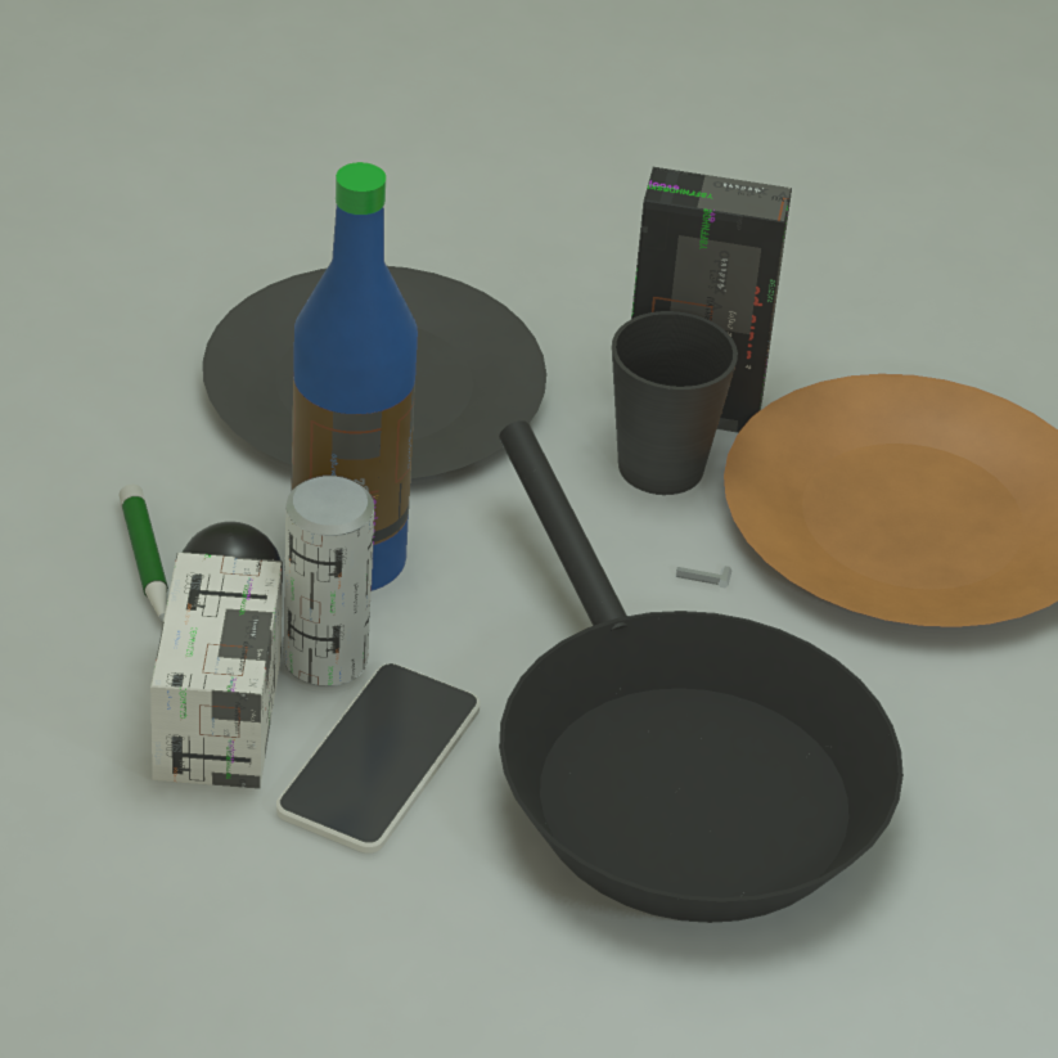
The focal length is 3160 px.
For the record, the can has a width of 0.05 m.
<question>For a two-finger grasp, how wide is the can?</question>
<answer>0.05 m</answer>
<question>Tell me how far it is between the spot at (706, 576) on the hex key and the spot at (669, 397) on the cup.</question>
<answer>Roughly 0.11 m</answer>
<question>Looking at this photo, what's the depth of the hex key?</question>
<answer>Roughly 1.96 m</answer>
